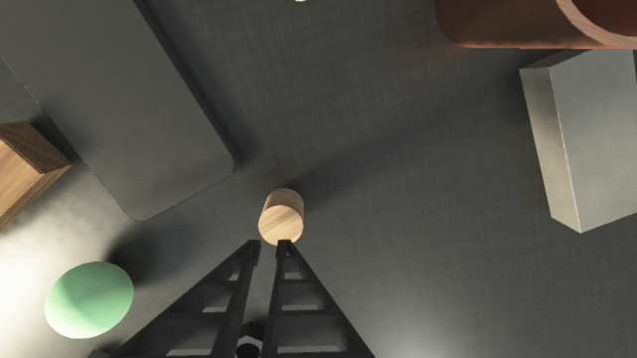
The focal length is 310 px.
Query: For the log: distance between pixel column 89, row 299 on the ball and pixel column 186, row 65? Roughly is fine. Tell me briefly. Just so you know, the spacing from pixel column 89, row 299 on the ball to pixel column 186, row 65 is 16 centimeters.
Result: Straight line: 16 centimeters.
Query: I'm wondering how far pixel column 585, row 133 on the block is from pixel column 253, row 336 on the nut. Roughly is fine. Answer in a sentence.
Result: I get 27 centimeters.
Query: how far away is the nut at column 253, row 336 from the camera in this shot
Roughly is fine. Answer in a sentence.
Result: The depth is 24 centimeters.
